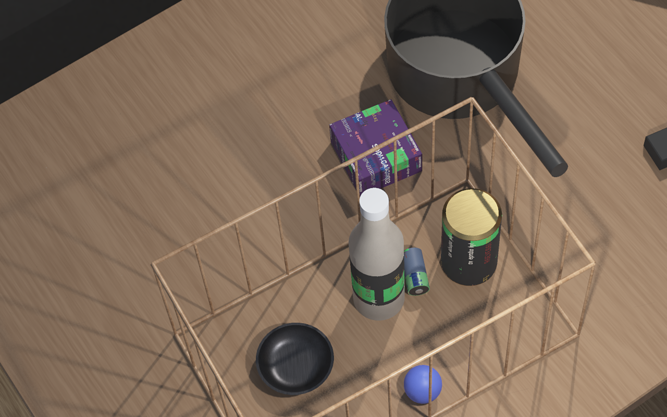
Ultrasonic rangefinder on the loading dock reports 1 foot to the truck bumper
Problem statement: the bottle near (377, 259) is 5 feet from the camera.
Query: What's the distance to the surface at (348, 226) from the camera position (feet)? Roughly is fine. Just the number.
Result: 6
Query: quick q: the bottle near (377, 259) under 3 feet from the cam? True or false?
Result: False
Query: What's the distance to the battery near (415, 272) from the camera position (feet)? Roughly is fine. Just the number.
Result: 5
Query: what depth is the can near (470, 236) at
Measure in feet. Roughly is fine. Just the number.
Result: 5
